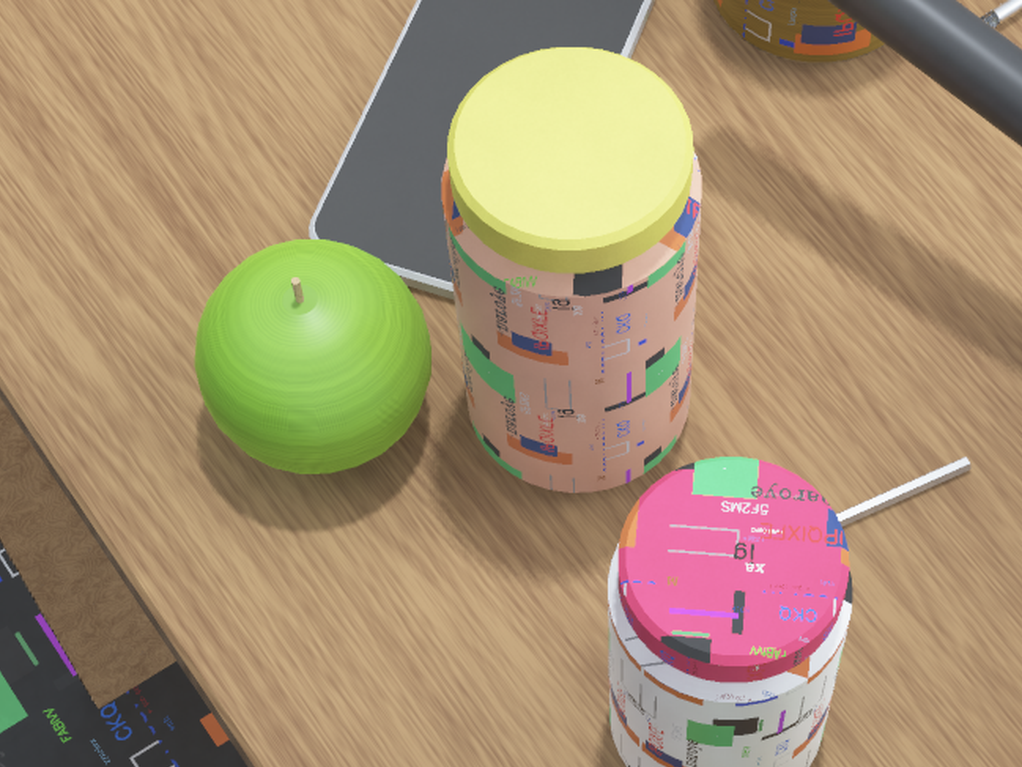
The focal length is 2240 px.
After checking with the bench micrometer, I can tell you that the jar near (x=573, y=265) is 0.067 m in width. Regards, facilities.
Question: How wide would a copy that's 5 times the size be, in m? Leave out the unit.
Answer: 0.335

